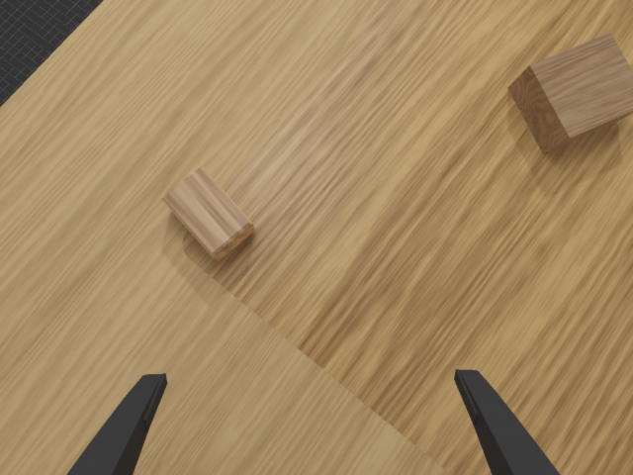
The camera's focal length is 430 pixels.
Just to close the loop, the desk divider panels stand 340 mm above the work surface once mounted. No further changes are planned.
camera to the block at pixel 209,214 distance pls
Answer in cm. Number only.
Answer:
23.7
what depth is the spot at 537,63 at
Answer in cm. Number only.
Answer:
26.3
